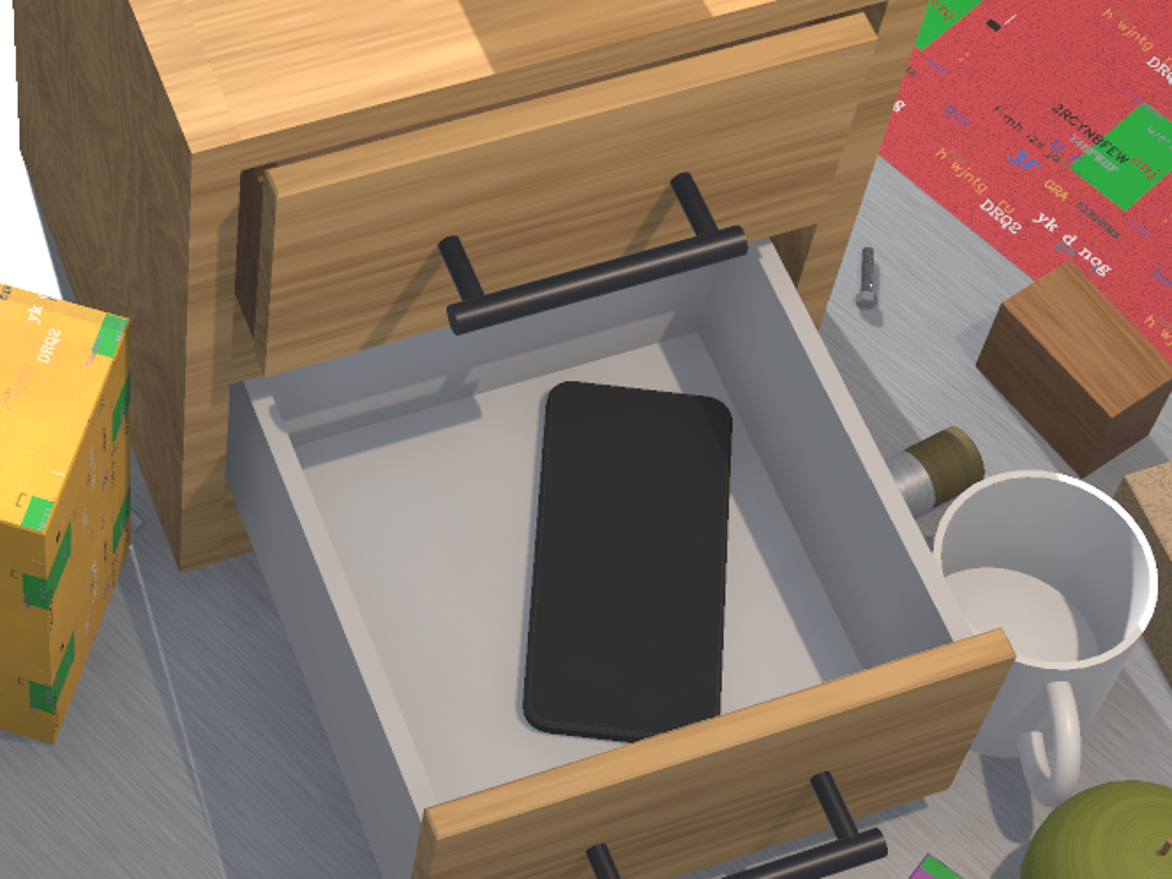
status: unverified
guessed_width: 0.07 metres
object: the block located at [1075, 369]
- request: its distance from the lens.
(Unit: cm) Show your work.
Actual size ≈ 8.0 cm
Edges: (1008, 298), (1142, 438)
Apparent size = √((1142 − 1008)² + (438 − 298)²) = 194 px
Focal length ≈ 3240 px
Depth = focal length × actual size / apparent size = 3240 × 8.0 / 194 = 133.6 cm
